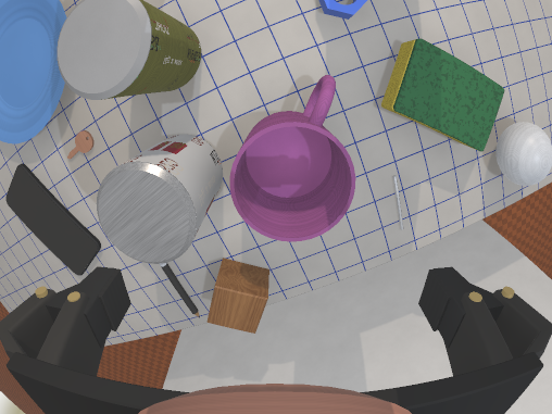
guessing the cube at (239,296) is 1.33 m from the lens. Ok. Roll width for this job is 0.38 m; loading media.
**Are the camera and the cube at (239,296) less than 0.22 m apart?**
no

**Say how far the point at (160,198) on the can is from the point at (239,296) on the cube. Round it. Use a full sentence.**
From the point at (160,198) on the can to the point at (239,296) on the cube it is 0.14 m.

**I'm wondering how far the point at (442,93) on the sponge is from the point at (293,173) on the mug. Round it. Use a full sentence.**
The direct distance between the point at (293,173) on the mug and the point at (442,93) on the sponge works out to 0.15 m.

